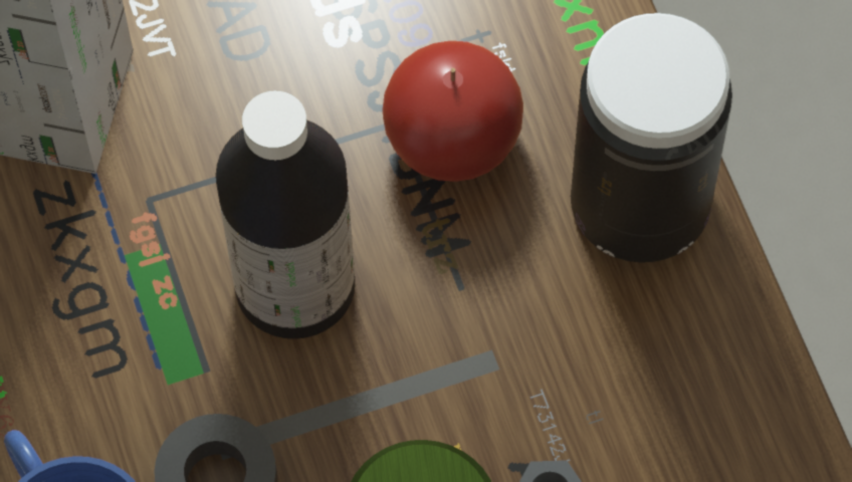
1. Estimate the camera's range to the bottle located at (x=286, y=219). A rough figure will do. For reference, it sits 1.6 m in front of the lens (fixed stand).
It's 1.6 m away.
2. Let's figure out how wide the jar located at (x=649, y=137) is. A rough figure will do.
0.1 m wide.
